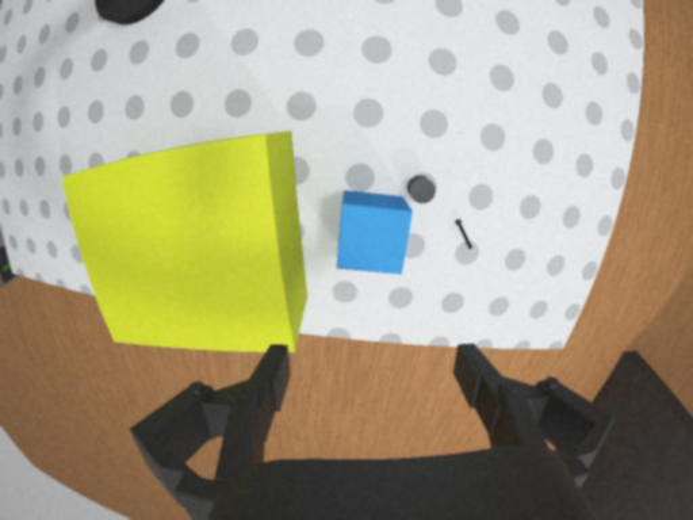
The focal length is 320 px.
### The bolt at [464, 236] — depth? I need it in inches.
10.7 inches.

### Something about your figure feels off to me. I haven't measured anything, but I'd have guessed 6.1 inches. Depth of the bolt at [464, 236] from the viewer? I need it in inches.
Depth: 10.7 inches.

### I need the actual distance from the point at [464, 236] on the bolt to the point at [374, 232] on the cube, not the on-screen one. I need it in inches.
roughly 3.8 inches

